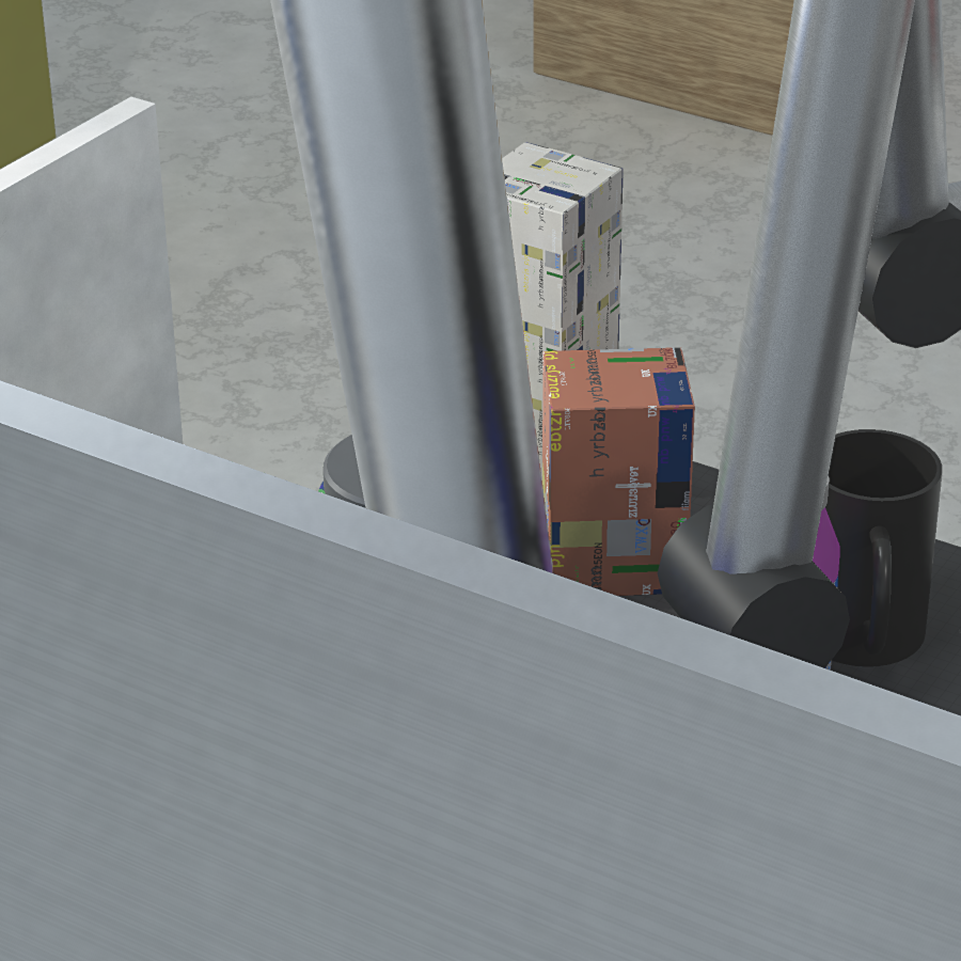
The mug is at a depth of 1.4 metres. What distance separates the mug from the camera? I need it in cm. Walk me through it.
Depth ≈ 140.0 cm (from the question)
So the depth is 140.0 cm.
